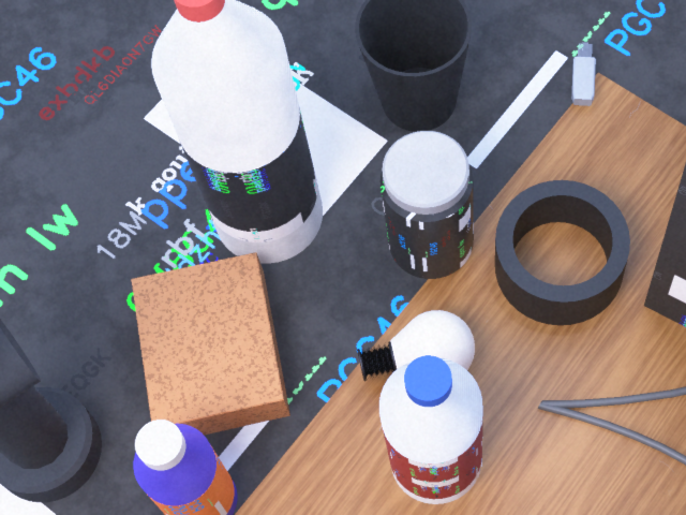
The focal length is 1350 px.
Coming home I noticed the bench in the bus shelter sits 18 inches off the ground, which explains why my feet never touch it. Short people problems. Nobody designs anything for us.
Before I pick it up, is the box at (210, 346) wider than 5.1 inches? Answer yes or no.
No.

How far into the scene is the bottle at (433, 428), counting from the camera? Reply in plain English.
Depth: 34 inches.

